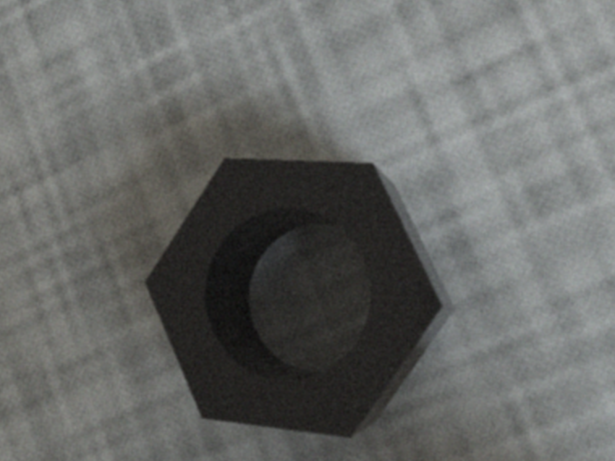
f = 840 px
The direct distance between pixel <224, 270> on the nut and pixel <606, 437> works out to 0.052 metres.
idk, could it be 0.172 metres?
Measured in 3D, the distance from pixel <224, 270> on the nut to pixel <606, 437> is 0.052 metres.
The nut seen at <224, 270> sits 0.108 metres from the camera.
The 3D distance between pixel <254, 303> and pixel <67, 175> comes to 0.036 metres.
